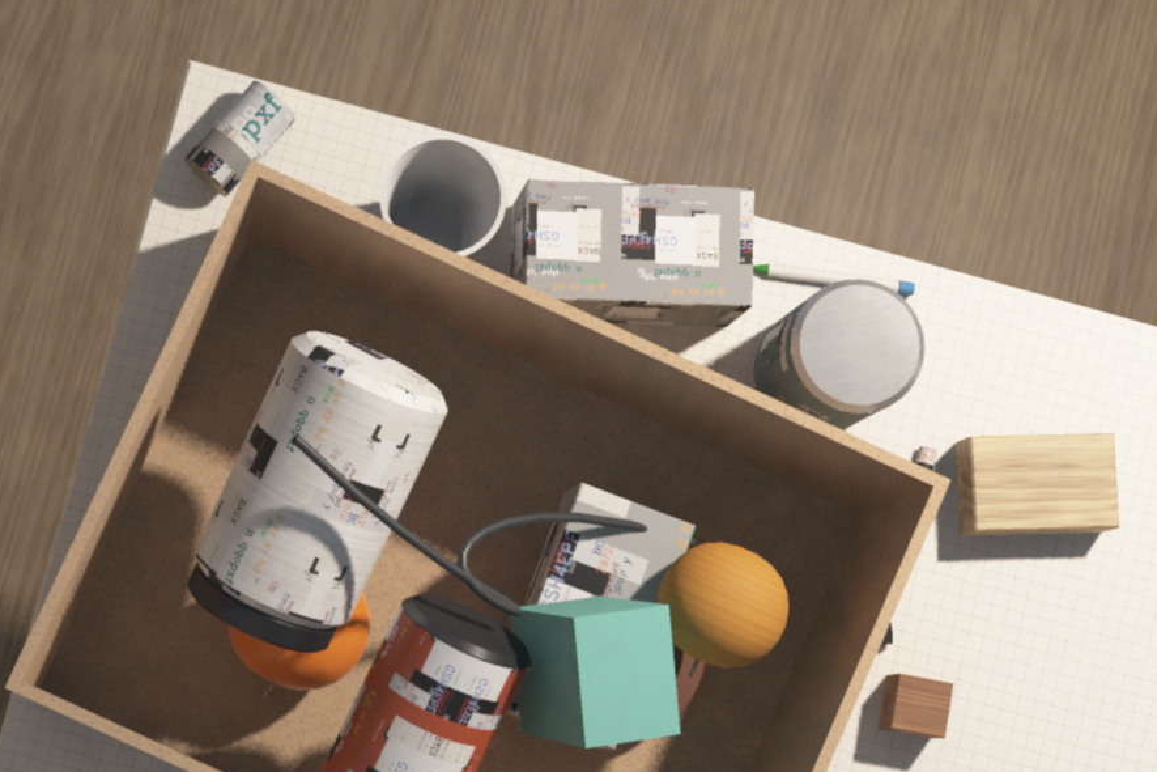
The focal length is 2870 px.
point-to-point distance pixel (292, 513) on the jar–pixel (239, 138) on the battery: 0.27 m
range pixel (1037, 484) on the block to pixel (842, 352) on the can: 0.16 m
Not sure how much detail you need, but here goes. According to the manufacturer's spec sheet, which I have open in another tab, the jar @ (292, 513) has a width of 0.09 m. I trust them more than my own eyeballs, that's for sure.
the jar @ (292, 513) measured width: 0.09 m
